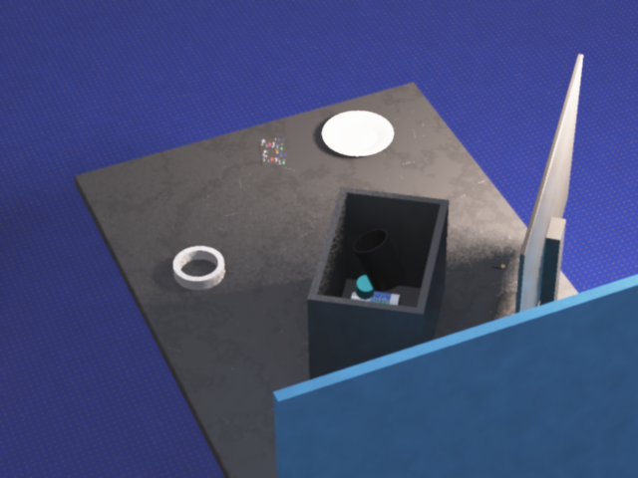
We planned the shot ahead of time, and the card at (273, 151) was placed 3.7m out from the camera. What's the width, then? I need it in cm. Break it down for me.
Distance from the camera: about 370.0 cm, as given
Edges: (261, 153), (286, 150)
Span in the image = sqrt((286 - 261)^2 + (153 - 150)^2) = 25 px
Focal length: about 1790 px
True span = distance from the camera * span in the image / focal length = 370.0 * 25 / 1790 = 5.2 cm
